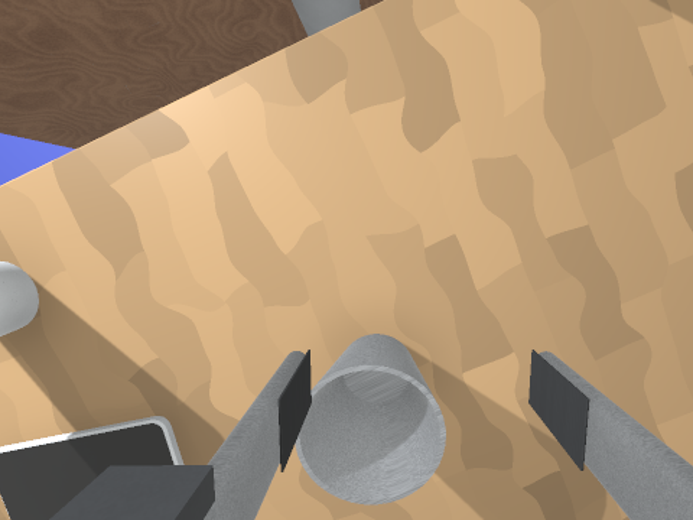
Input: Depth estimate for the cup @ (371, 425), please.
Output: 235 mm.
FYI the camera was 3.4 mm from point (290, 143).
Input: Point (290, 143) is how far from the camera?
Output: About 243 mm, going by the photo. Is 3.4 mm a typo?
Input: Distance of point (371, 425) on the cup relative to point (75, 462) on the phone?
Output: 243 mm.
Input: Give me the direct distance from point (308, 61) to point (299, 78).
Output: 13 mm.
